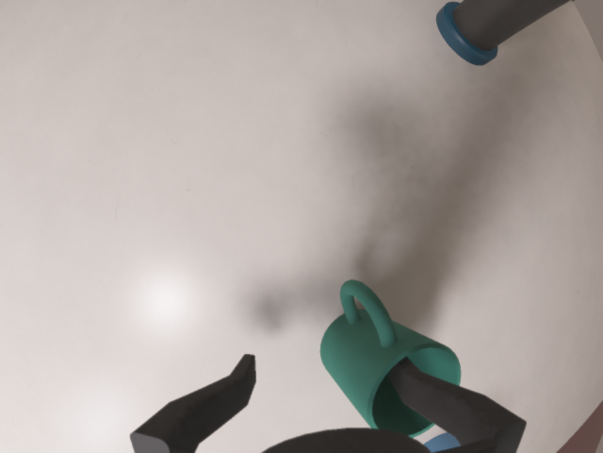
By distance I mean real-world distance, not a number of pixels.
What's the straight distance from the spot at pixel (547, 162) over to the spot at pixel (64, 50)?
58.5 centimeters.
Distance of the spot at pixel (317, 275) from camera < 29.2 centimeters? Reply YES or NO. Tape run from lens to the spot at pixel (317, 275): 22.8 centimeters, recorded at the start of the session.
YES.
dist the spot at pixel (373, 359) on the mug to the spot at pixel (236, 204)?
14.3 centimeters.
